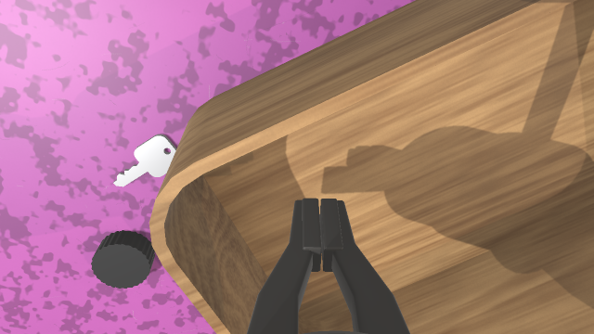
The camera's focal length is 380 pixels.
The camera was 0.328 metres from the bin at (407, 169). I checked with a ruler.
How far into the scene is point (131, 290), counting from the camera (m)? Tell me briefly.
0.35 metres from the camera.

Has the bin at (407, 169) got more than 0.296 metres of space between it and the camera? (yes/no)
Yes

